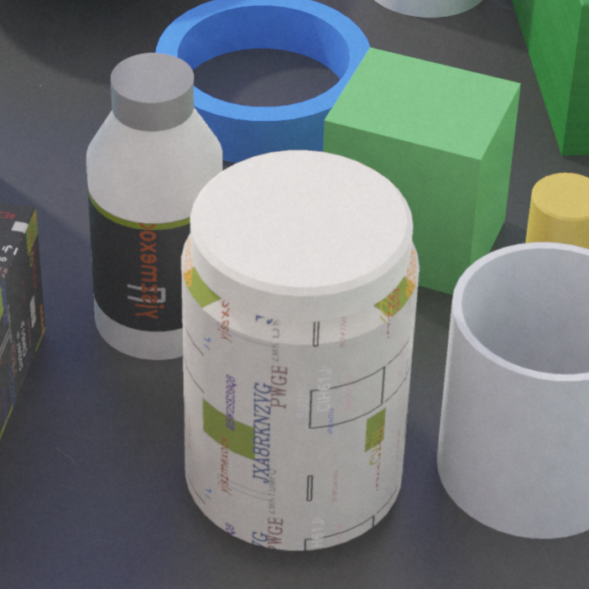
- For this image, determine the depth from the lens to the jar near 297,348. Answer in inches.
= 25.9
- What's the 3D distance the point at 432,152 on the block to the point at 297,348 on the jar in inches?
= 6.2
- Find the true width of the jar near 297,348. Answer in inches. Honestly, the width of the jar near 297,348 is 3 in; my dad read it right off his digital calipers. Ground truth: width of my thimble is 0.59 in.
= 3
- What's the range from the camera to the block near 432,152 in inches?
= 30.9
